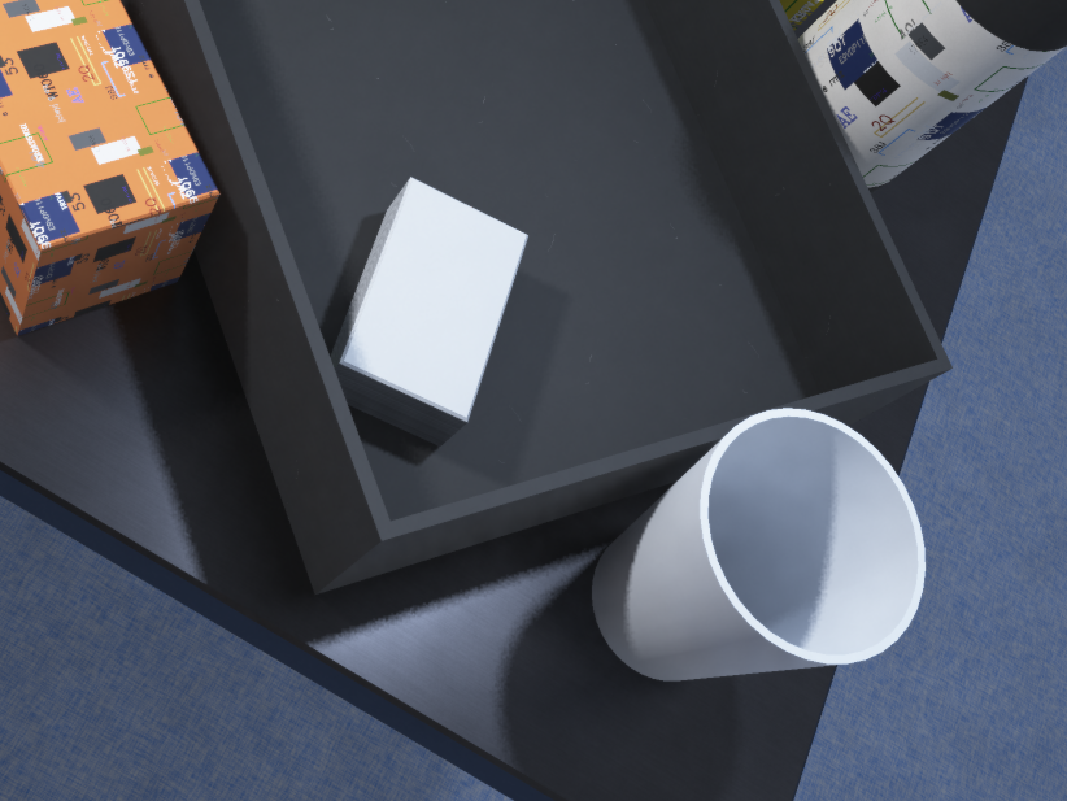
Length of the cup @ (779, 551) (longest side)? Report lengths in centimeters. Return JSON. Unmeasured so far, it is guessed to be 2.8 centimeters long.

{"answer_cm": 12}

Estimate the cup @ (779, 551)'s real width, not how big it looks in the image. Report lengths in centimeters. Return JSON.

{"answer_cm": 8.5}

